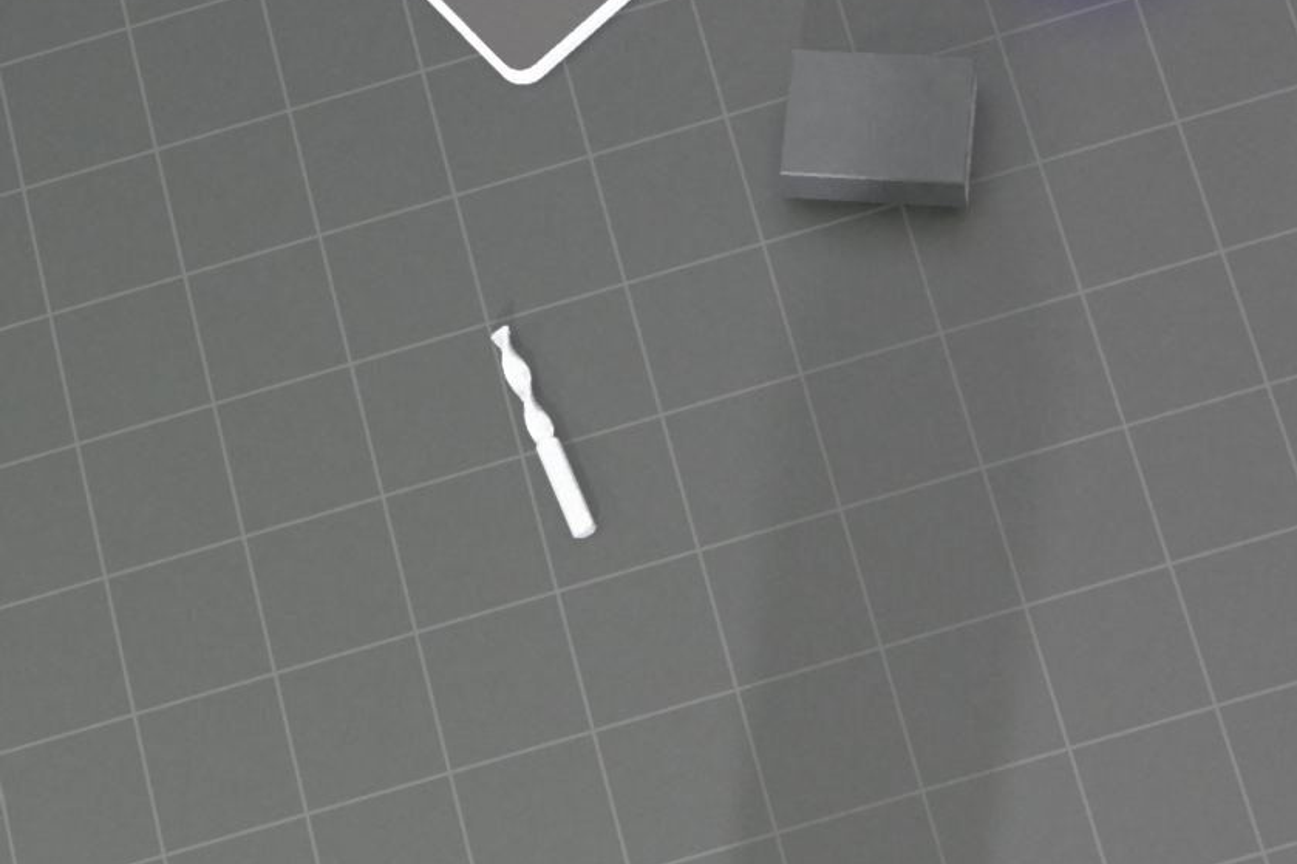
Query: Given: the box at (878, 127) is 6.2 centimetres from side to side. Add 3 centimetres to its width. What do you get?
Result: 9.2 centimetres.
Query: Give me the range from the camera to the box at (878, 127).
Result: 89.5 centimetres.
